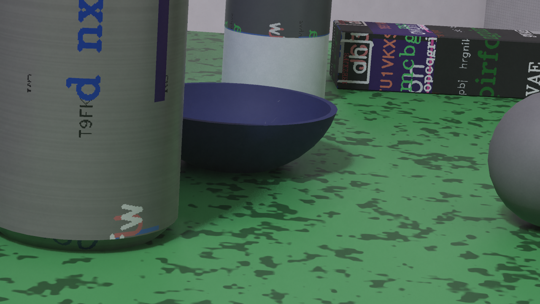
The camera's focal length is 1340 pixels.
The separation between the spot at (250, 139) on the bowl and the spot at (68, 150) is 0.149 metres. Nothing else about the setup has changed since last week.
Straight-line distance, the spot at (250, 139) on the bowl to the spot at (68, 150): 0.149 metres.
